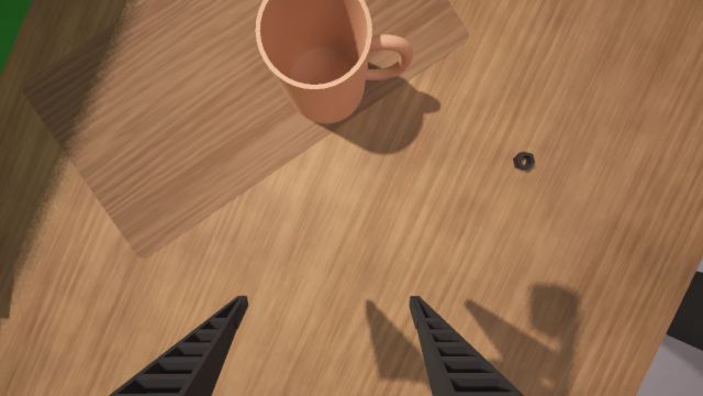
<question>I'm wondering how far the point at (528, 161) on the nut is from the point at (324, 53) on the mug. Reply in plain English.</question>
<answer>About 9.2 inches.</answer>
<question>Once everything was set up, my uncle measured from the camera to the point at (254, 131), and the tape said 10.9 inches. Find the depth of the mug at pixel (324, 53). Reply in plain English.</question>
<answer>The camera is 10.7 inches from the mug at pixel (324, 53).</answer>
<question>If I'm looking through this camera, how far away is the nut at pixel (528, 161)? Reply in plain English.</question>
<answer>It's 10.9 inches away.</answer>
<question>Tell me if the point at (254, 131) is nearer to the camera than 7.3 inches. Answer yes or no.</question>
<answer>No.</answer>
